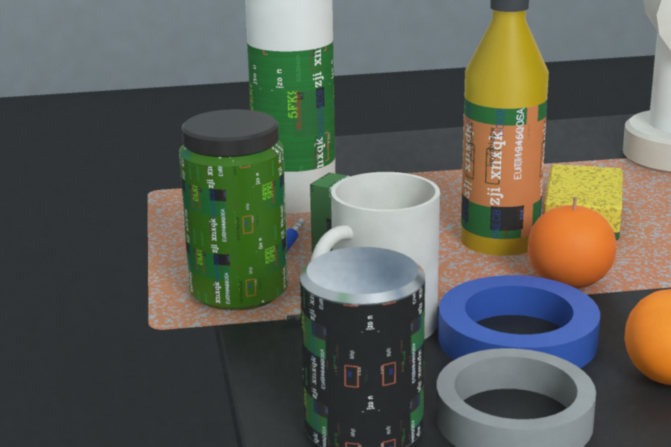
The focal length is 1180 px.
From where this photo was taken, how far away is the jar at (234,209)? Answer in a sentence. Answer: Its depth is about 85 cm.
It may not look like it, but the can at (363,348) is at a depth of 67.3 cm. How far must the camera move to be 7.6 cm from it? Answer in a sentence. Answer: Going by the figure you gave, it's 59.7 cm.
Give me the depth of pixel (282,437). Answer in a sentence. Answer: That's 73 cm.
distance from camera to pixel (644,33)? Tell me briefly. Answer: 466.3 cm from the camera.
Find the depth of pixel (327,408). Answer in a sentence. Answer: The depth is 69.7 cm.
